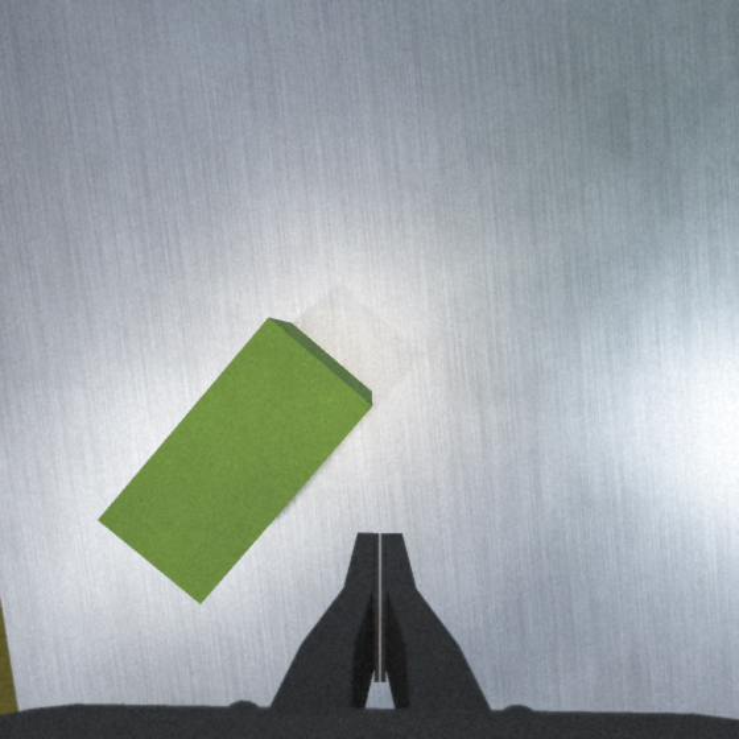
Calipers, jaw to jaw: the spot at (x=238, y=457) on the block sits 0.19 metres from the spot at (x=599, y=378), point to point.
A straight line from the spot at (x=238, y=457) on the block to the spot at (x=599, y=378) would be 0.19 metres long.
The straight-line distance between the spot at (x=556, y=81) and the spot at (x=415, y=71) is 0.073 metres.
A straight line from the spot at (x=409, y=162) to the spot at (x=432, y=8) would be 0.078 metres long.
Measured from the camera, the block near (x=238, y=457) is 0.193 metres away.
